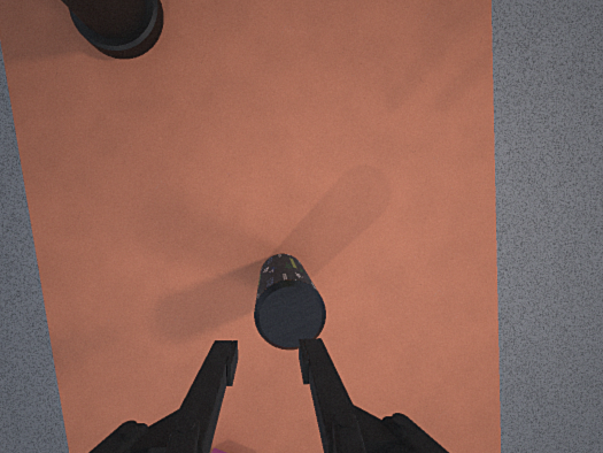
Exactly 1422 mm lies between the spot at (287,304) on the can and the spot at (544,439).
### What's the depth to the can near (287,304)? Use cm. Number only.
16.5

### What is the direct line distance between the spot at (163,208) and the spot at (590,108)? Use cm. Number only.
133

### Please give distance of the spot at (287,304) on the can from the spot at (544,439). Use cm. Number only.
142.2

